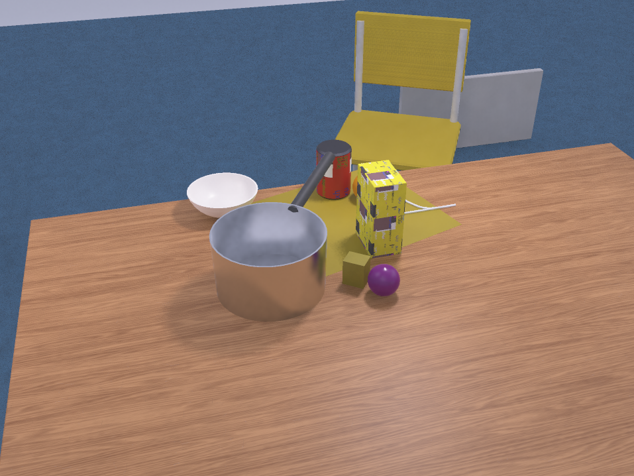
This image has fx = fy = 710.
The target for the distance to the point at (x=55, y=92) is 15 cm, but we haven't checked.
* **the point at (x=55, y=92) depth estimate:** 418.2 cm
